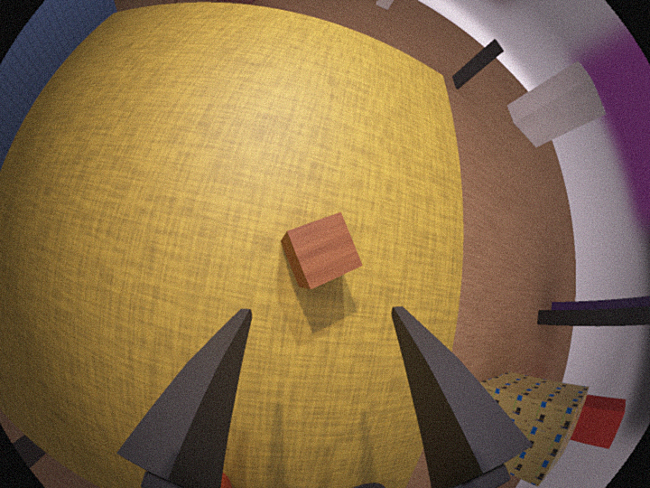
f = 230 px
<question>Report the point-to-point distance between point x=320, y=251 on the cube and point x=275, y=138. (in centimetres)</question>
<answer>13.6</answer>
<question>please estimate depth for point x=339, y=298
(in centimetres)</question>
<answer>21.7</answer>
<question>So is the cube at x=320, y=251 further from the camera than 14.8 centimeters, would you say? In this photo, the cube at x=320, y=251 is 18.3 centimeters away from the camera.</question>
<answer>yes</answer>
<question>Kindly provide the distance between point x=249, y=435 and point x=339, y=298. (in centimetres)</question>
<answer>18.6</answer>
